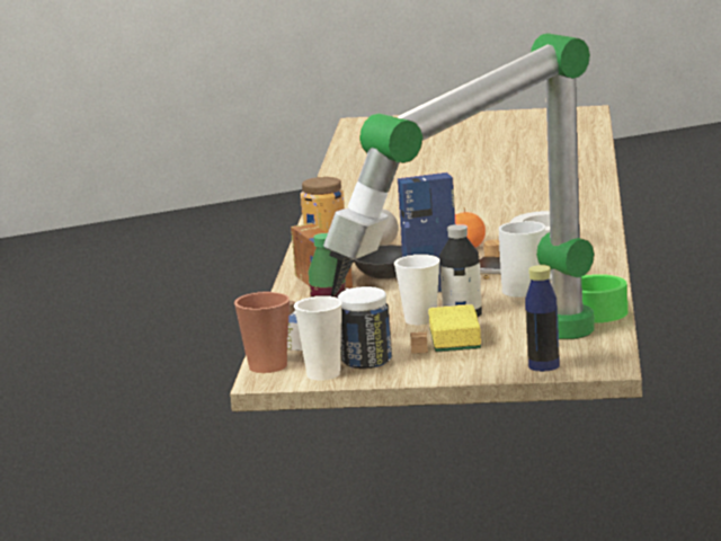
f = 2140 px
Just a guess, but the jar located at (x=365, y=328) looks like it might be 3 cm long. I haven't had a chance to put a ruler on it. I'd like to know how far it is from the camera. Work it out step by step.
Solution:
Actual size ~ 11.8 cm
Edges: (363, 287), (366, 367)
Size in the image = sqrt((366 - 363)**2 + (367 - 287)**2) = 80 px
Depth = focal length * actual size / size in the image = 2140 * 11.8 / 80 = 315.6 cm
